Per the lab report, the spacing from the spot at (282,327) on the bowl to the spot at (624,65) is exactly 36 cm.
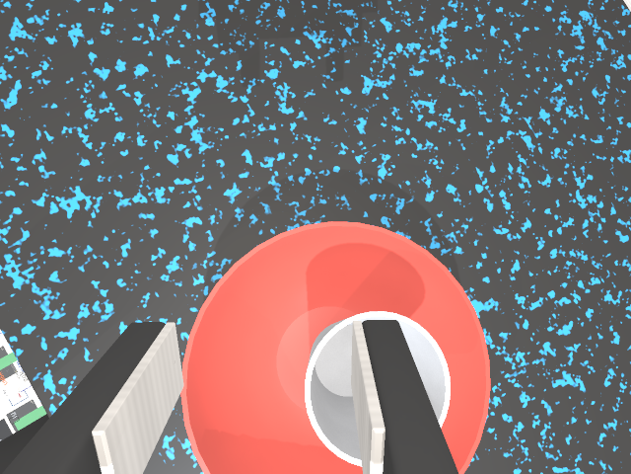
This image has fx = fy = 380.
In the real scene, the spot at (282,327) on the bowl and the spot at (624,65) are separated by 36 cm, point to point.
